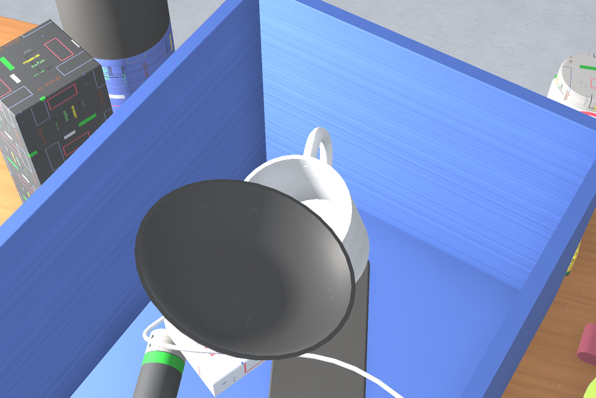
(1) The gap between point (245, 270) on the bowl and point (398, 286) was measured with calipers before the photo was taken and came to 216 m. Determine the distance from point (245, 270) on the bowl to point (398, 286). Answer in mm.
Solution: About 216 mm, going by the photo. Is 216 m a typo?
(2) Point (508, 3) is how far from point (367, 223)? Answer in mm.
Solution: 1484 mm
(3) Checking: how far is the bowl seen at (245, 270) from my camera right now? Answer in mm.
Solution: 614 mm
